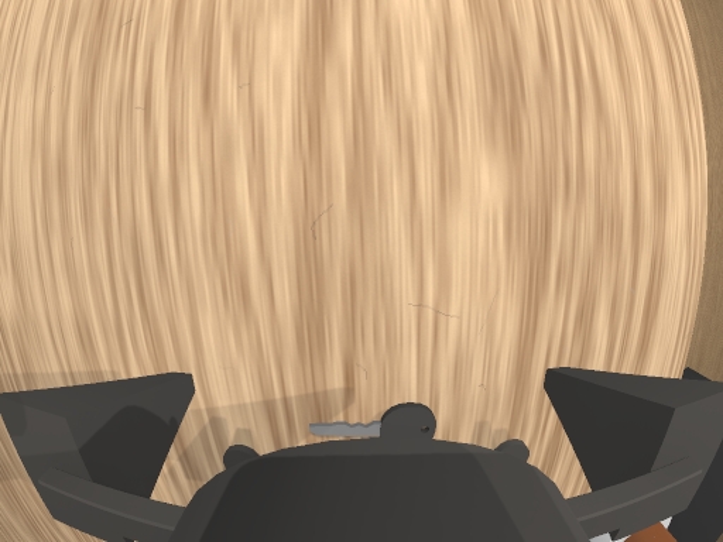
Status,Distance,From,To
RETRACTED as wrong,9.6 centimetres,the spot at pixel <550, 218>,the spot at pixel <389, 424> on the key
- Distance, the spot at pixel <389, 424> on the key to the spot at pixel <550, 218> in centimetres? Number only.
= 11.3
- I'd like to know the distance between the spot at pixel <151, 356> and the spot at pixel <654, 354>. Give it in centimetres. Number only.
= 26.4
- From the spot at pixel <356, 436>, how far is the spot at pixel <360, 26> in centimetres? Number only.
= 17.6
